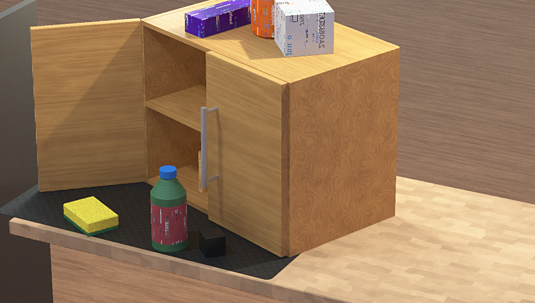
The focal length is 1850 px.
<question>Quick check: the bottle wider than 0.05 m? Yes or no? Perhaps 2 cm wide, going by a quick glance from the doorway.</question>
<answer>Yes.</answer>
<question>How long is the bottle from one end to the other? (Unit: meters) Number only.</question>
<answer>0.16</answer>
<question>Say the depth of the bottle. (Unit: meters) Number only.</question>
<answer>3.25</answer>
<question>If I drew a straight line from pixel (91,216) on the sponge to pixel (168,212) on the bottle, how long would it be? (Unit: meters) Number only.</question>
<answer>0.18</answer>
